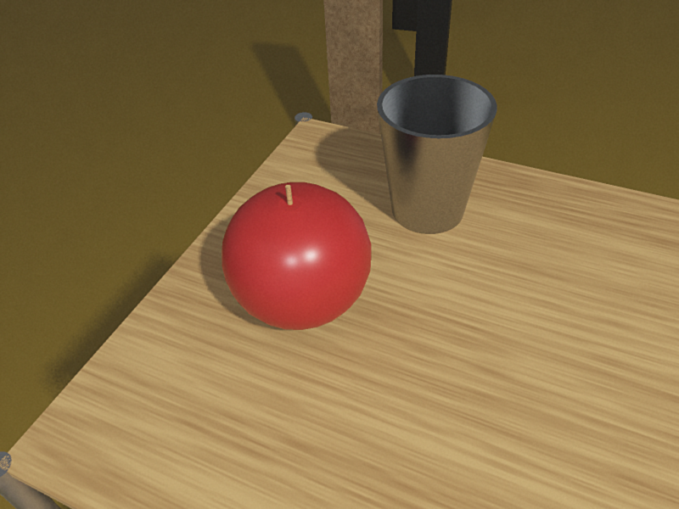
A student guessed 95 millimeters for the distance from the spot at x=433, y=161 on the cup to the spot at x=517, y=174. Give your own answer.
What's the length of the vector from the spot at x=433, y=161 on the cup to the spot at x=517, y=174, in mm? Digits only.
111
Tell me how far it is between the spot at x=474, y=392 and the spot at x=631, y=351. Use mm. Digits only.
85
